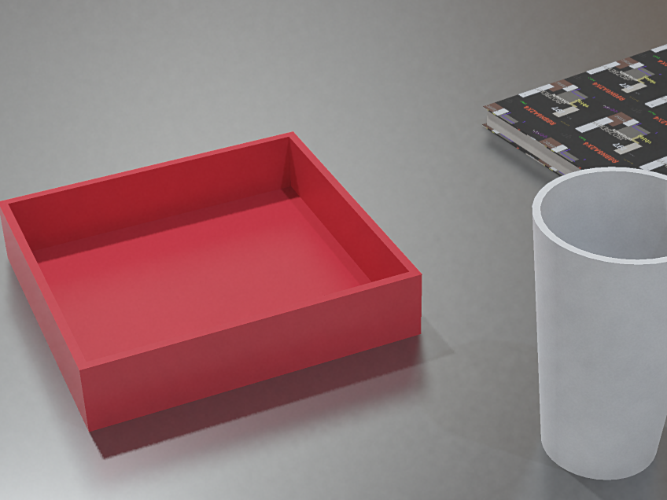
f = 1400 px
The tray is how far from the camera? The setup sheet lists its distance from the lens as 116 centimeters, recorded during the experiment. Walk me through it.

Distance from the camera = 116.0 cm, as given
No estimate is needed, so the answer is 116.0 cm.
